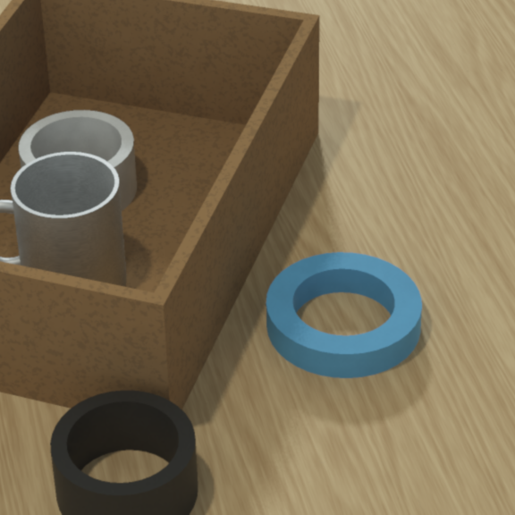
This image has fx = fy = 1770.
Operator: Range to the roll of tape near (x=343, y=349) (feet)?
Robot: 4.2
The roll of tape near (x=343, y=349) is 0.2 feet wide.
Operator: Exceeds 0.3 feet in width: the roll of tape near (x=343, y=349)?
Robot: no
